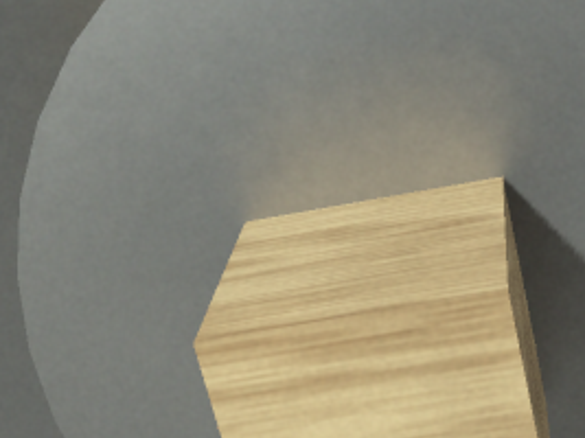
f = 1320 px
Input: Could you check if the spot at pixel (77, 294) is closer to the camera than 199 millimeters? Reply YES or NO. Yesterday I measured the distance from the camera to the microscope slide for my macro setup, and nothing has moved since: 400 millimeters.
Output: YES
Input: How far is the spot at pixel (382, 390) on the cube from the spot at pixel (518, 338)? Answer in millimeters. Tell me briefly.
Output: Straight line: 14 millimeters.
